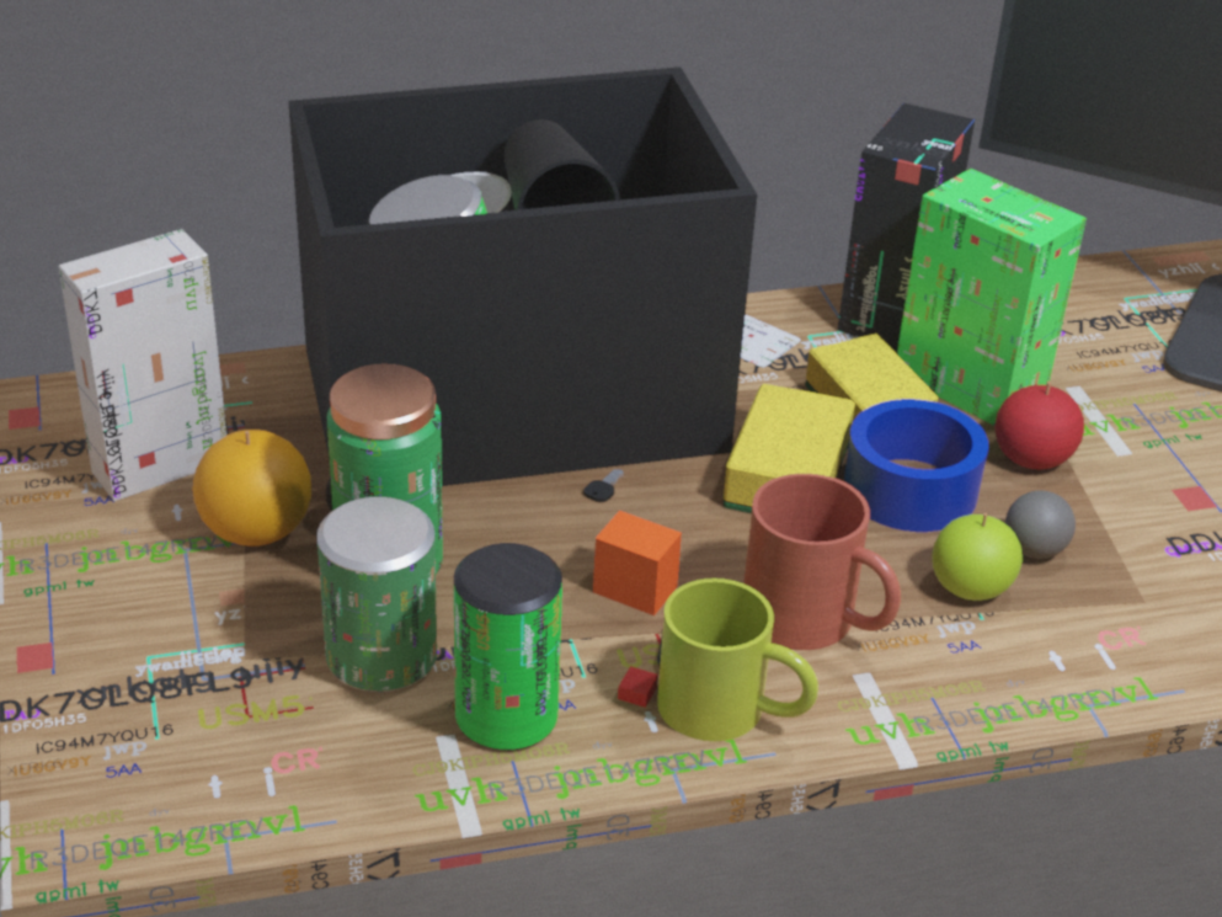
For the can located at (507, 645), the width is 6.4 cm.
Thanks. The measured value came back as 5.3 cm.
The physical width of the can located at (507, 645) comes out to 5.3 cm.
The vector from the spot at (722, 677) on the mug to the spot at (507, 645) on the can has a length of 11.5 cm.
